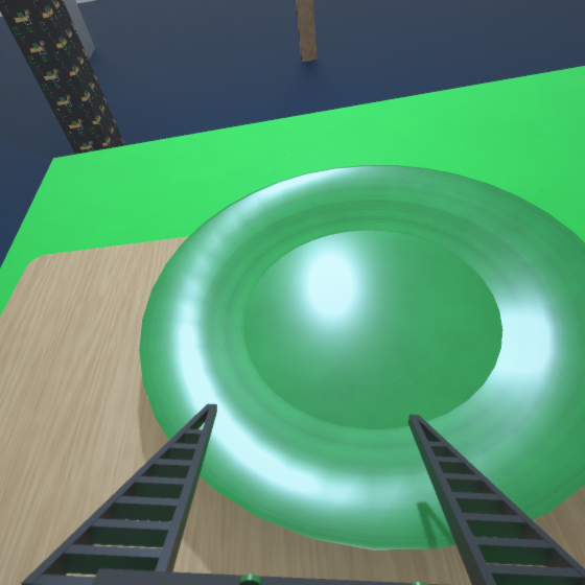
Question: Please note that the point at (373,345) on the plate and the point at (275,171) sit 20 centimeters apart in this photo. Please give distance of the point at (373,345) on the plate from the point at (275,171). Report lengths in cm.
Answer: 20 centimeters

